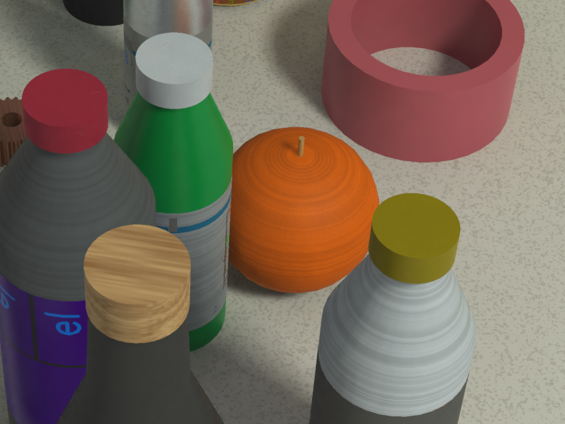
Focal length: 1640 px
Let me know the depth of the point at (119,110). 83.7 centimetres.
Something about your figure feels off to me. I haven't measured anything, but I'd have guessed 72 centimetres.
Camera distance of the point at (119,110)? 83.7 centimetres or so.
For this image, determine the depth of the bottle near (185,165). I'd say 65 centimetres.
